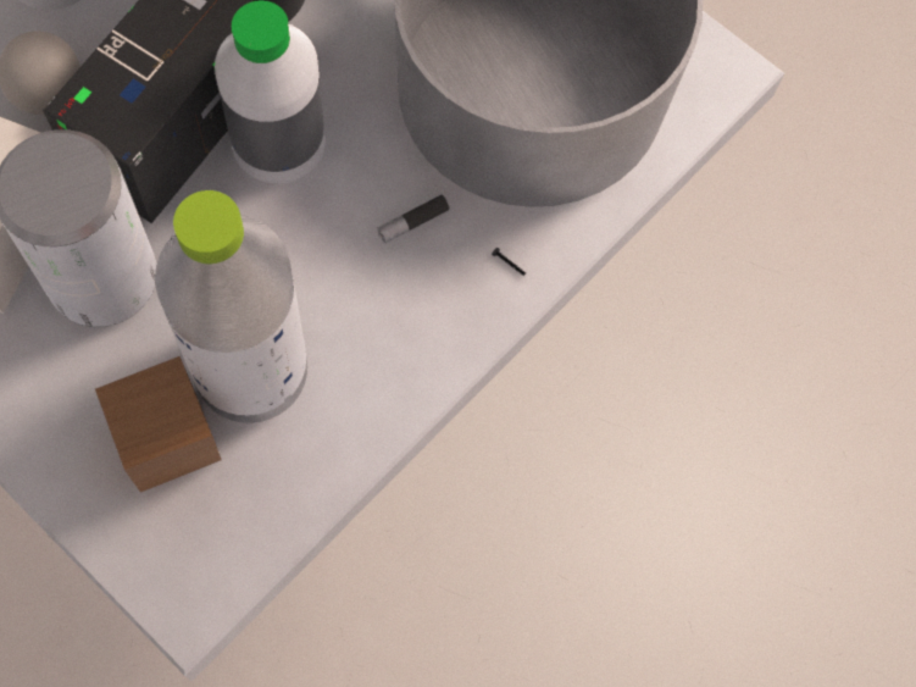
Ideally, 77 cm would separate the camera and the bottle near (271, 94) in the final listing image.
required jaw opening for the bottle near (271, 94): 5 cm
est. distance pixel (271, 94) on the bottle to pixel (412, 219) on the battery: 12 cm
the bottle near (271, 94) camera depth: 74 cm
